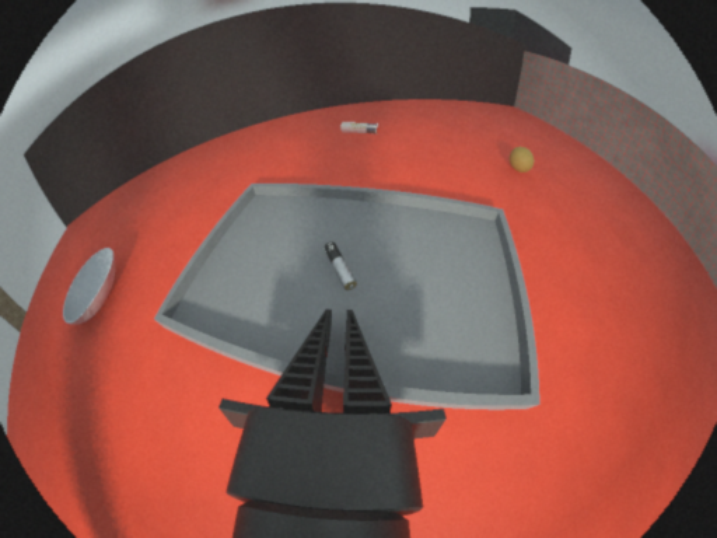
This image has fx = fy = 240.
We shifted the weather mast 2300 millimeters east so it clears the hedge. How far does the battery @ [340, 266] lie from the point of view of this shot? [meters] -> ~0.177 meters
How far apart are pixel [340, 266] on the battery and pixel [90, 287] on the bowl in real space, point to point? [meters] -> ~0.353 meters
